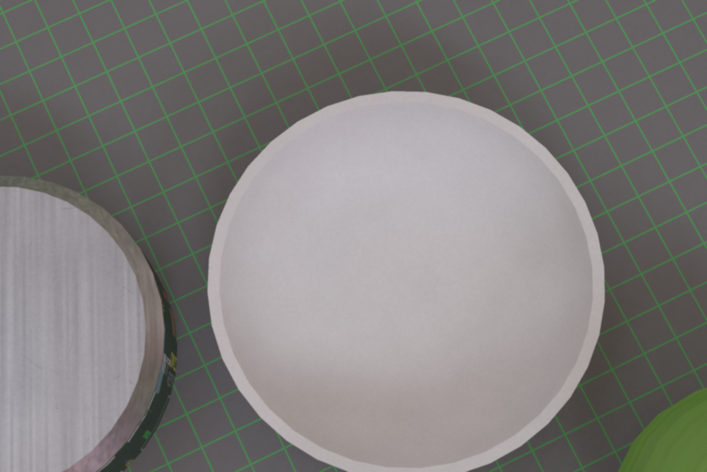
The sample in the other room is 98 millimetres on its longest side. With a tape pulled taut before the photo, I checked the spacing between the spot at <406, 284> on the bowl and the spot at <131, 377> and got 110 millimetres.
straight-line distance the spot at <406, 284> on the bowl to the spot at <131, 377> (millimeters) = 110
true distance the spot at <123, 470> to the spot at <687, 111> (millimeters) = 250
